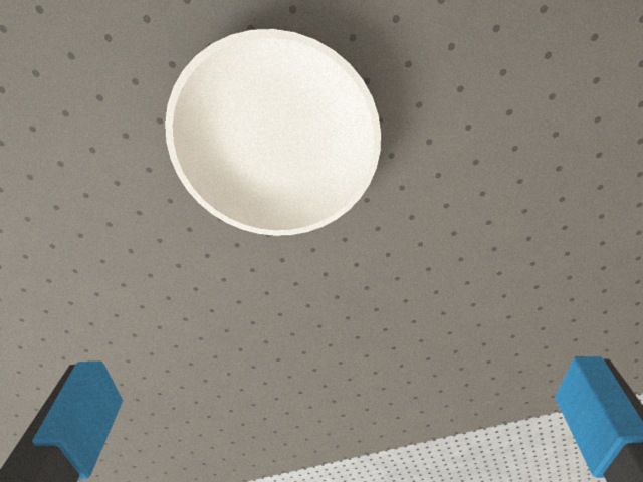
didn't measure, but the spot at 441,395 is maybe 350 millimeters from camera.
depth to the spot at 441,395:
316 millimeters
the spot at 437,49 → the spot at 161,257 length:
177 millimeters
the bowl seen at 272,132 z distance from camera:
199 millimeters
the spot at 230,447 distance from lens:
351 millimeters
